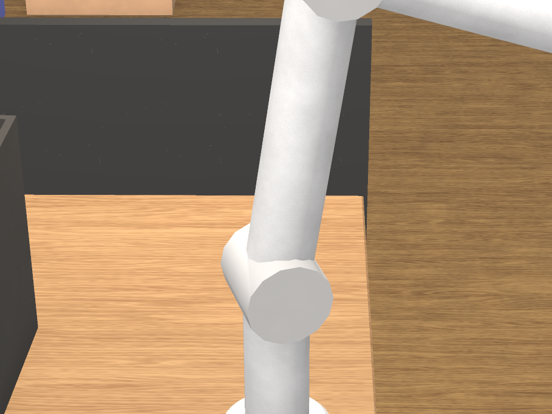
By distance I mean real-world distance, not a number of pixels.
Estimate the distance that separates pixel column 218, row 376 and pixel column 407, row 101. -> Roughly 256 cm.
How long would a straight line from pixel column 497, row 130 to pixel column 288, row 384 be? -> Roughly 259 cm.
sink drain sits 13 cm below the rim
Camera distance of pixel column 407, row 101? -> Roughly 386 cm.
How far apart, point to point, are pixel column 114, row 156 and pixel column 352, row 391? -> Roughly 53 cm.
